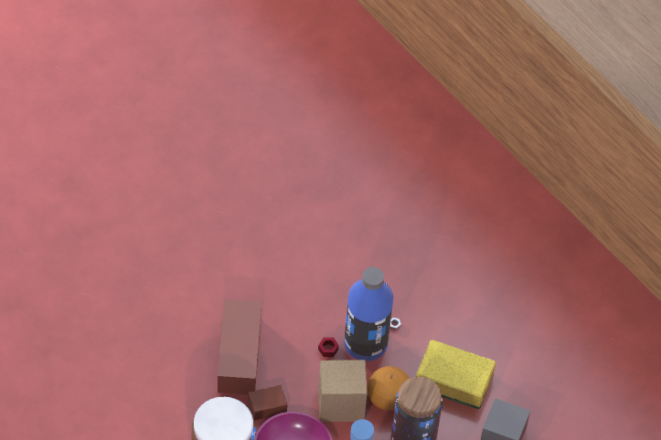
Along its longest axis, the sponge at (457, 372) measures 0.1 meters.
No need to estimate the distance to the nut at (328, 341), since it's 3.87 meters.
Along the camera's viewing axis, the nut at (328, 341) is 3.87 meters out.
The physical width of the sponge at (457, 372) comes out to 0.07 meters.
